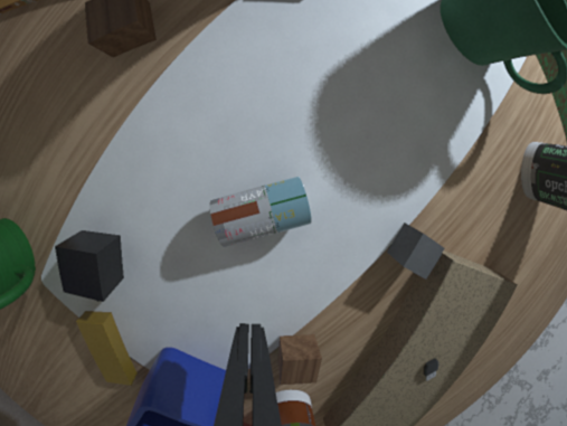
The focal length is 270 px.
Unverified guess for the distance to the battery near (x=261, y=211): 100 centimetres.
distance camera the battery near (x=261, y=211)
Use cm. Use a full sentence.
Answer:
Along the camera's viewing axis, the battery near (x=261, y=211) is 16.2 centimetres out.
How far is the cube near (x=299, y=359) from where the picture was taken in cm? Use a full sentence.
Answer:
Along the camera's viewing axis, the cube near (x=299, y=359) is 19.6 centimetres out.
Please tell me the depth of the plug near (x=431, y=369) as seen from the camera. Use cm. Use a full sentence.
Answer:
The plug near (x=431, y=369) sits 21.3 centimetres from the camera.
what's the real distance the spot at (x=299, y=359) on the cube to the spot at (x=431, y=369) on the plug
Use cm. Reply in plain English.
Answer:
Straight-line distance, the spot at (x=299, y=359) on the cube to the spot at (x=431, y=369) on the plug: 14.6 centimetres.
